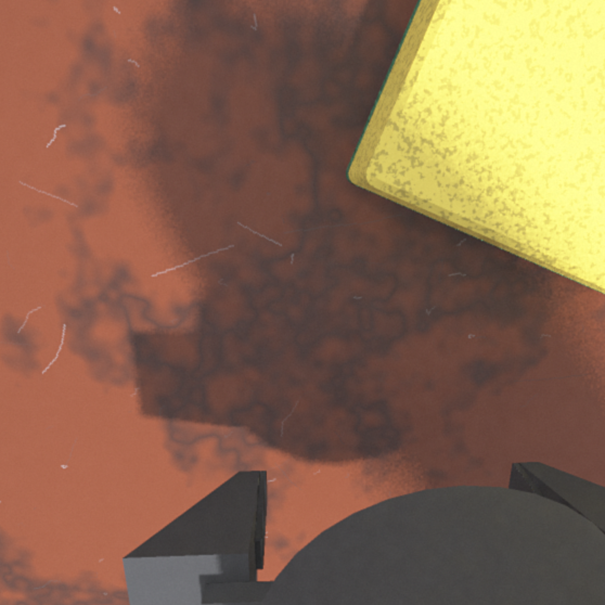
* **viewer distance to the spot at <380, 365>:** 16.5 cm
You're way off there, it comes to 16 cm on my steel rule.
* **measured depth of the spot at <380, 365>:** 16 cm
